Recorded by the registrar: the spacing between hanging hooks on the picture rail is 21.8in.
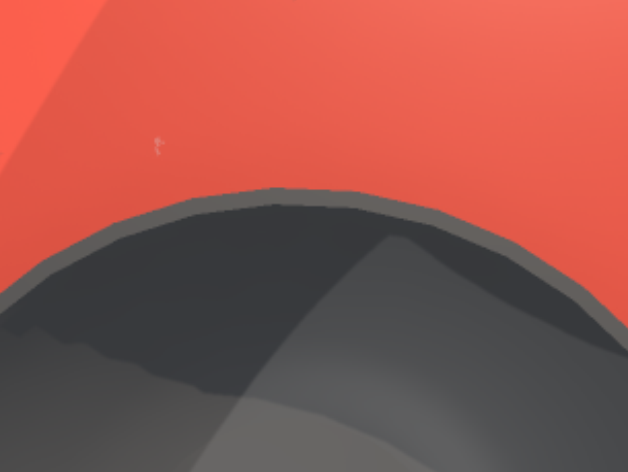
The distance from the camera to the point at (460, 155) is 9.6in.
